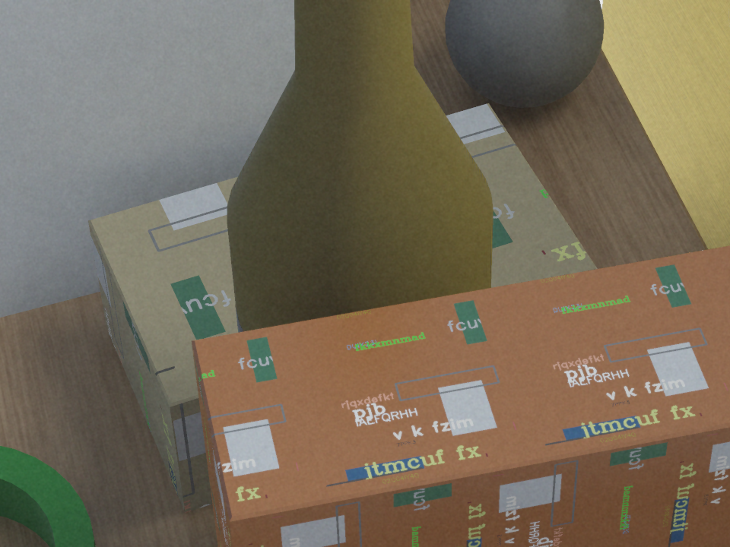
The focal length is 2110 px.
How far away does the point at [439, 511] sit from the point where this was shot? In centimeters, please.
The point at [439, 511] has a depth from the camera of 51.5 cm.
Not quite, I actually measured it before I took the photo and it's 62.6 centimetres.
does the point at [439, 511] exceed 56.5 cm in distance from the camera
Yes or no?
yes
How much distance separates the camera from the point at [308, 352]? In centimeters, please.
Measured from the camera, the point at [308, 352] is 64.9 cm away.
